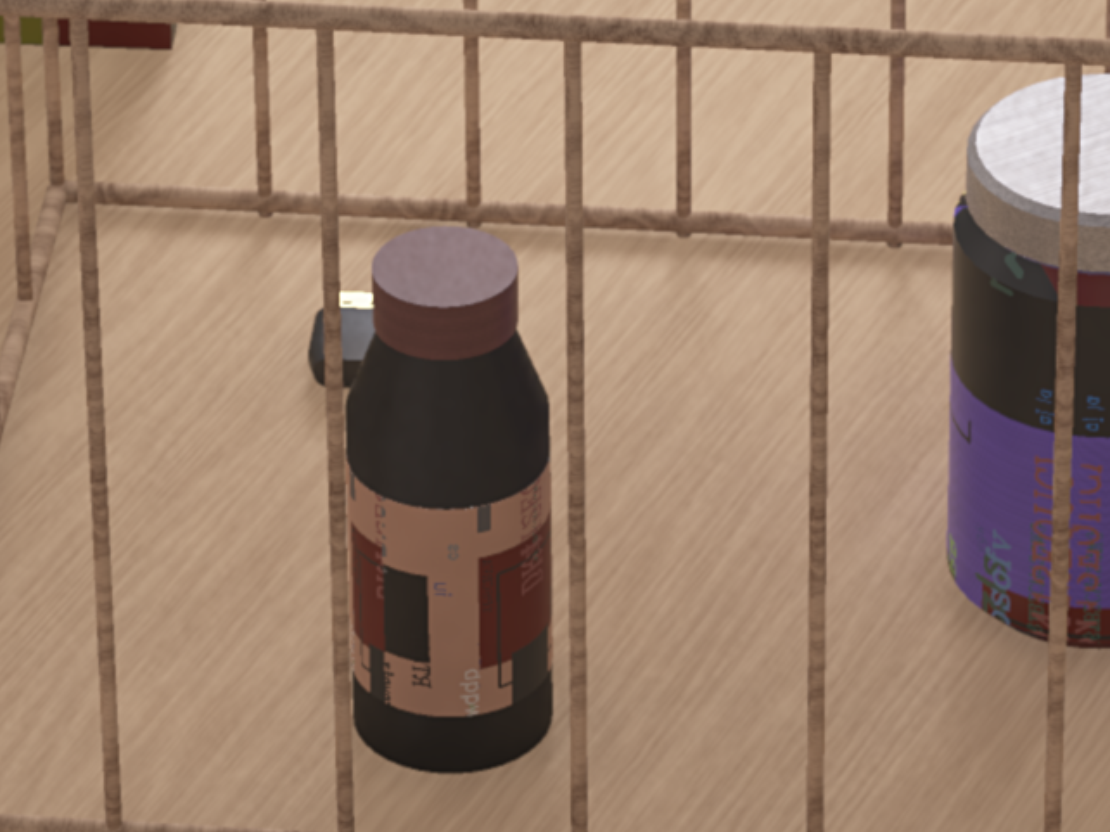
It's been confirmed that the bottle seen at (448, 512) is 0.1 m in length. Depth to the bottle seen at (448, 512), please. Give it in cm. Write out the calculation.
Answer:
Real span = 10.0 cm (as stated)
Opposite edges: (443, 227), (454, 773)
Apparent span = sqrt((454 - 443)^2 + (773 - 227)^2) = 546 px
Focal length: about 8650 px
Distance = focal length * real span / apparent span = 8650 * 10.0 / 546 = 158.4 cm
